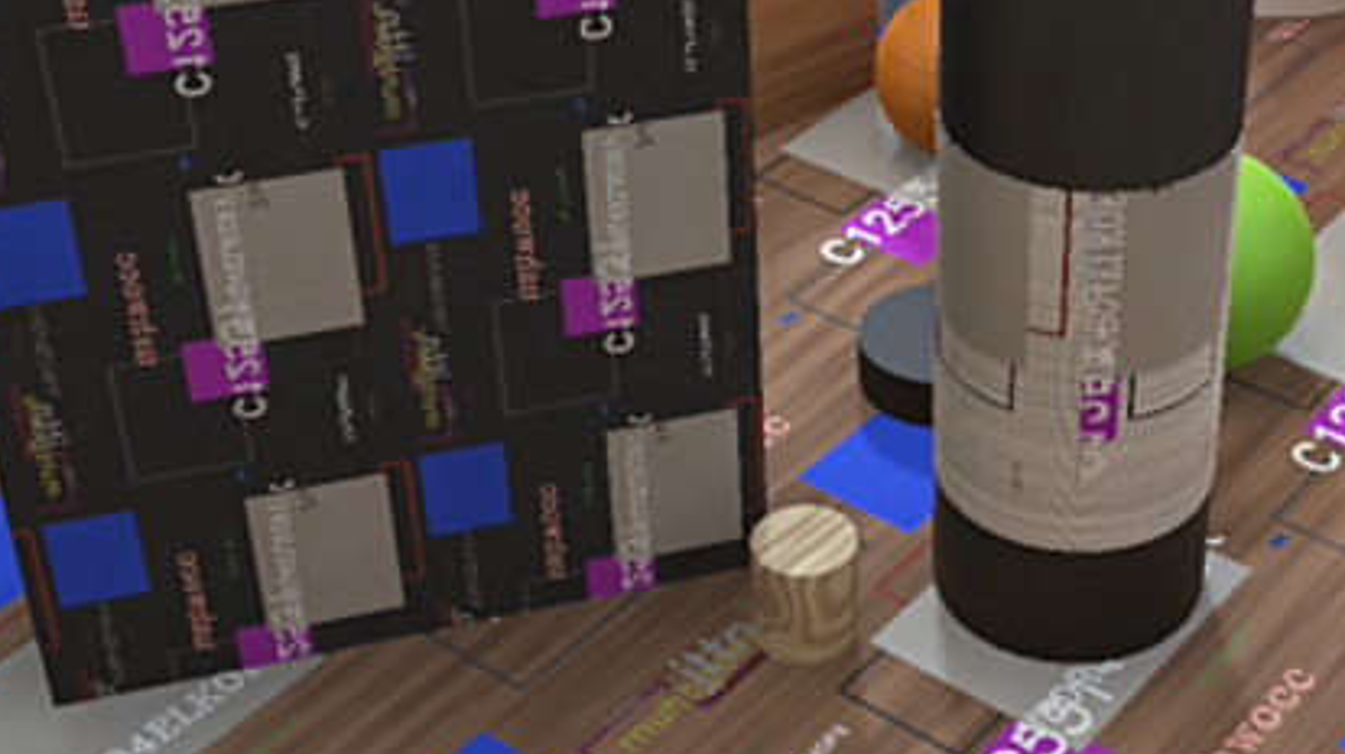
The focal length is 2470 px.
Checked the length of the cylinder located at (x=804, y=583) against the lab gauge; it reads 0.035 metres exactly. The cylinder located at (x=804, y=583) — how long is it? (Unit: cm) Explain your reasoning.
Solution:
True size = 3.5 cm (your figure)
There's nothing to calculate: the length is 3.5 cm.
